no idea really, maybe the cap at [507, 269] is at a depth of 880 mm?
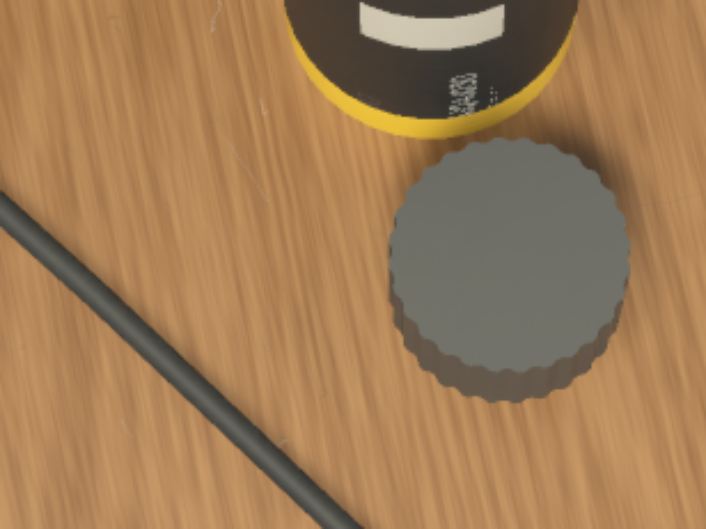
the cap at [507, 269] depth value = 822 mm
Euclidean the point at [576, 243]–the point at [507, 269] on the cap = 15 mm
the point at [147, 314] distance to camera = 851 mm
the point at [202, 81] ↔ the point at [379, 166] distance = 42 mm
